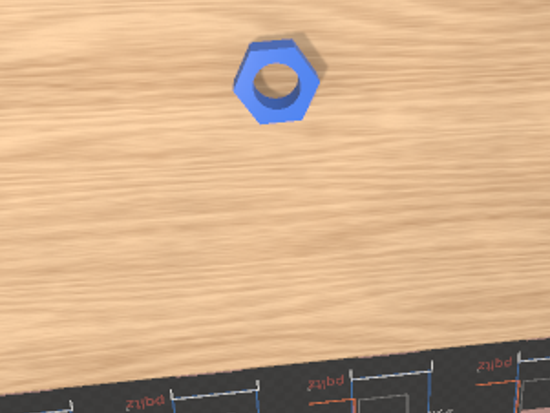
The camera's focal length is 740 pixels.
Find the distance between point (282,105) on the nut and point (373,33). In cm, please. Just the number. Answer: 6.2
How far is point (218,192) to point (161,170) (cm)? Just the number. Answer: 3.3
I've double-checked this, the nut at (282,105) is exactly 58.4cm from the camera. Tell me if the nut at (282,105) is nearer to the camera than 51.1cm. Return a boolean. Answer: false
